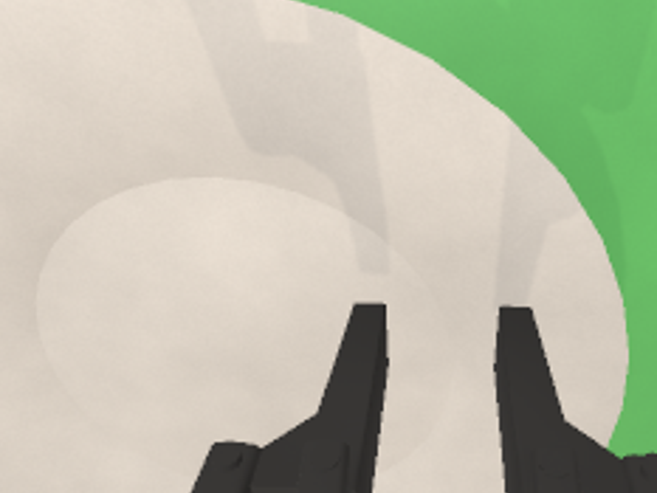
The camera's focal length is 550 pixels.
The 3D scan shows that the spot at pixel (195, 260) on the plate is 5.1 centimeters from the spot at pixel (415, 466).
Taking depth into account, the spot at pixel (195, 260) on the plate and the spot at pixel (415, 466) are 5.1 centimeters apart.
